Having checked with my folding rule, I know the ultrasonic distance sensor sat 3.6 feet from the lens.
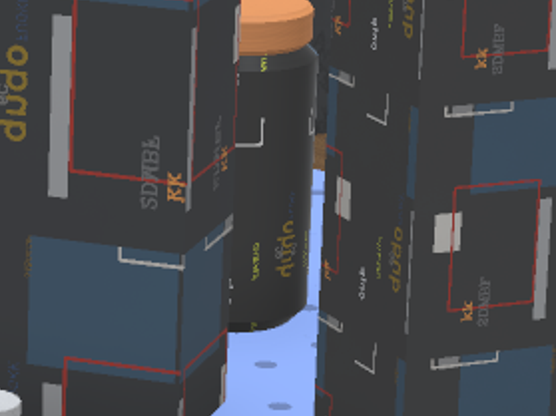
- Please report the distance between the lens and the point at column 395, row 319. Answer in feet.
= 4
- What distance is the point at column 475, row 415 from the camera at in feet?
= 4.1
